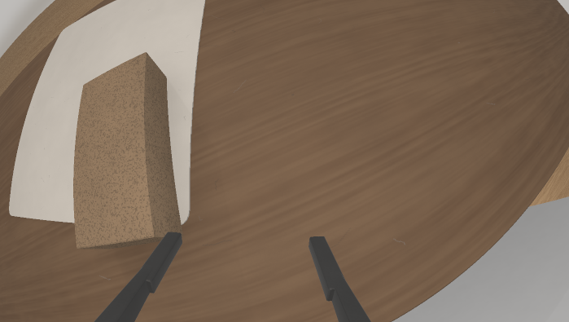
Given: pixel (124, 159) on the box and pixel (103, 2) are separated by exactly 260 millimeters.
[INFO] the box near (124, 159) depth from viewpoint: 94 millimeters.
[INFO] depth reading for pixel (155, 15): 163 millimeters.
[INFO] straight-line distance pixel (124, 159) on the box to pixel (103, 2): 260 millimeters.
